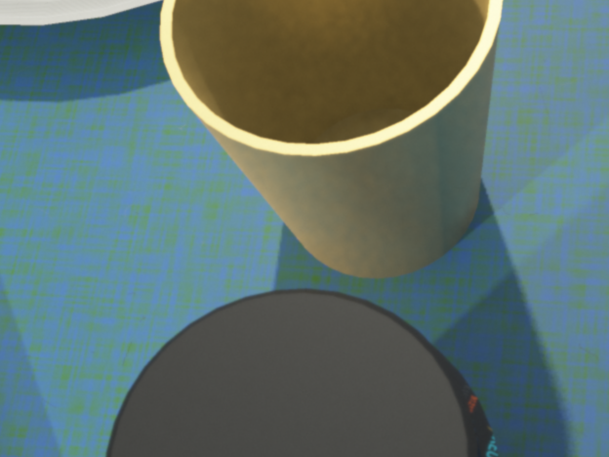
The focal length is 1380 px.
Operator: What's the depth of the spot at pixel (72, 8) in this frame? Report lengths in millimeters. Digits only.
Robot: 489
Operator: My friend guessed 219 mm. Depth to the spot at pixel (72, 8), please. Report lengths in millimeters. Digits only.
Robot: 489
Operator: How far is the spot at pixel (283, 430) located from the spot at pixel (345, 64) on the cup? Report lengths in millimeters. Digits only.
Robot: 184
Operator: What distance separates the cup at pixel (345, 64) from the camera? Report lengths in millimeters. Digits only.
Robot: 447
